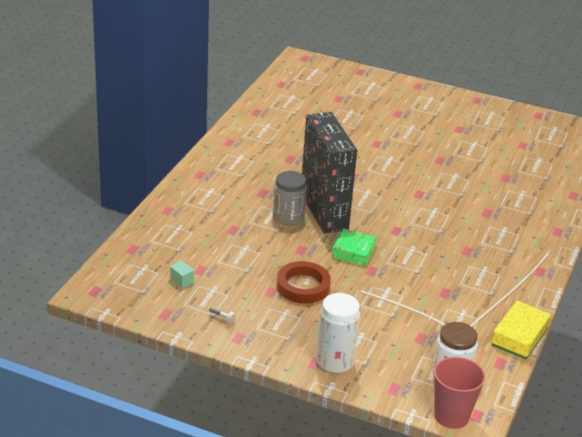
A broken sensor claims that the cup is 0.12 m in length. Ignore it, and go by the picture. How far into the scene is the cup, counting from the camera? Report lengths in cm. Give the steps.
Real span ≈ 12.7 cm
Edges: (459, 357), (459, 428)
Apparent span = 428 - 357 = 71 px
Focal length ≈ 1240 px
Depth = focal length × real span / apparent span = 1240 × 12.7 / 71 = 221.8 cm
